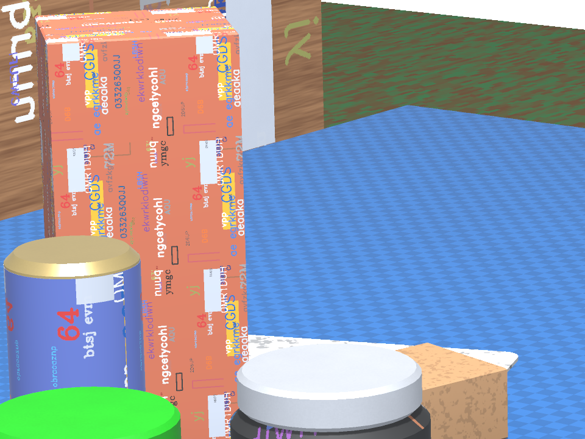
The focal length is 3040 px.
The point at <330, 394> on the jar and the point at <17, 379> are 13.6 cm apart.
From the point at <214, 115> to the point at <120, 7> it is 74.6 cm.
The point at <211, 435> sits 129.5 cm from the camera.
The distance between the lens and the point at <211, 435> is 129.5 cm.
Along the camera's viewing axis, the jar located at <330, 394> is 111.2 cm out.
